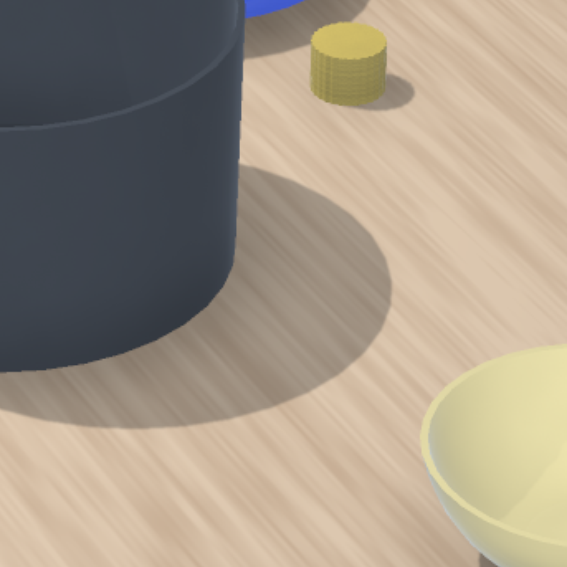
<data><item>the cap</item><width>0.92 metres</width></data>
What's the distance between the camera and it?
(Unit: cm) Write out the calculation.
0.92 metres can't be right, so I'll go by the picture.
Physical size ≈ 3.3 cm
Edges: (311, 63), (385, 63)
Apparent size = 385 − 311 = 74 px
Focal length ≈ 4580 px
Depth = focal length × physical size ÷ apparent size = 4580 × 3.3 ÷ 74 = 204.2 cm
